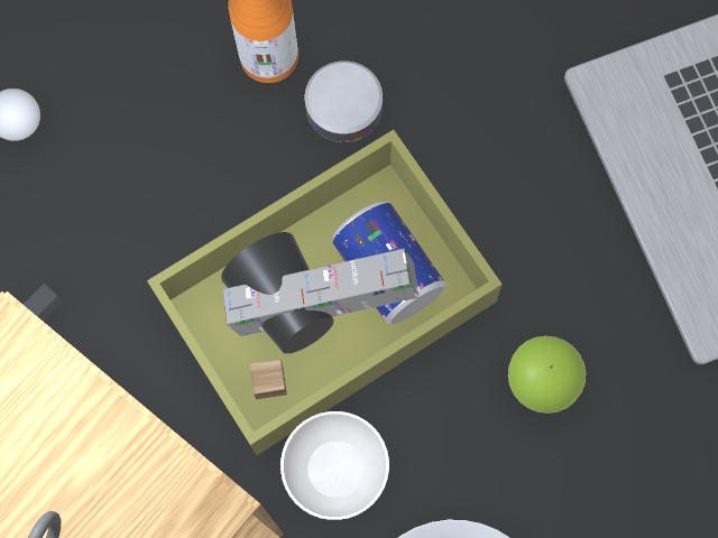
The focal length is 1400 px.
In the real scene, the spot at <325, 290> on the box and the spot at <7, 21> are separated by 51.2cm, point to point.
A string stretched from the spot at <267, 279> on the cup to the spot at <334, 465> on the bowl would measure 20.6cm.
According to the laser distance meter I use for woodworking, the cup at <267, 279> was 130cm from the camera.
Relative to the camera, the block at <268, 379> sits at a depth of 132.5cm.
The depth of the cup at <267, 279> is 130cm.
